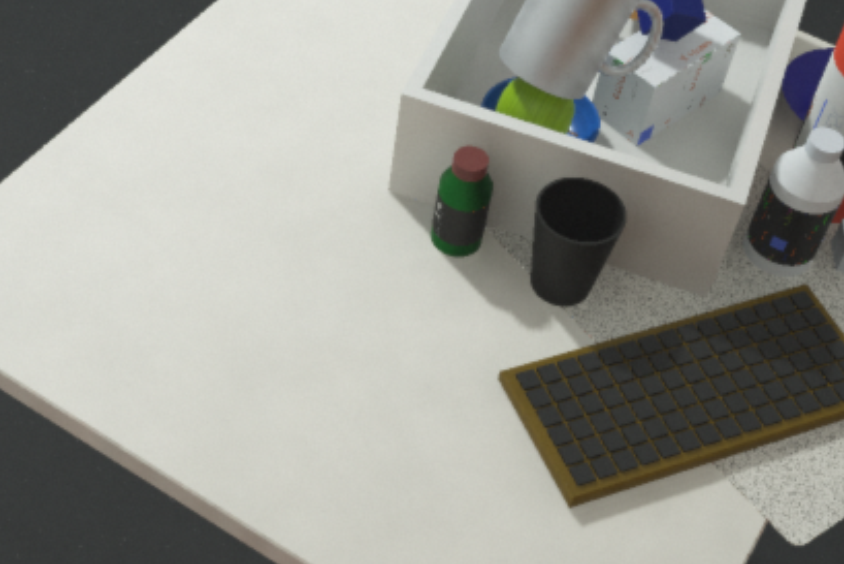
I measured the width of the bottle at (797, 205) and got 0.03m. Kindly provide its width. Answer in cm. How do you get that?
Actual span = 3.0 cm (your figure)
So the width is 3.0 cm.
